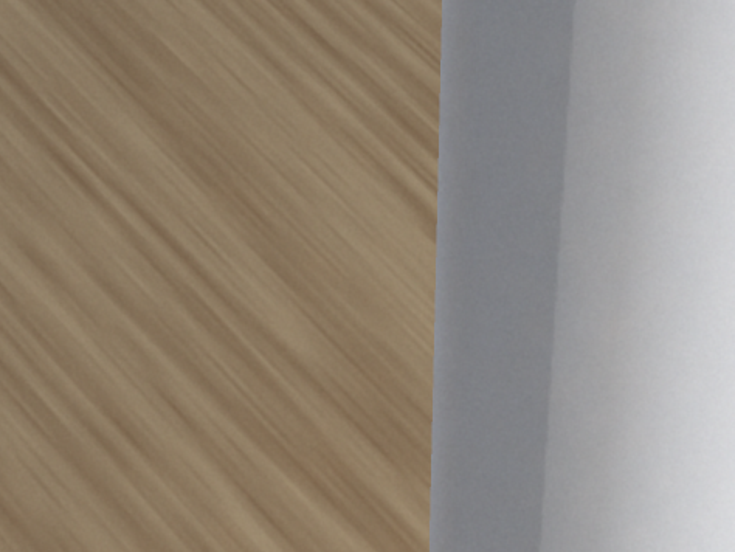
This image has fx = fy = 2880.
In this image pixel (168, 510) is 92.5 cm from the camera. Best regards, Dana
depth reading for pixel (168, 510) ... 92.5 cm
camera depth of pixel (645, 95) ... 23.7 cm
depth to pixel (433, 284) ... 98.5 cm
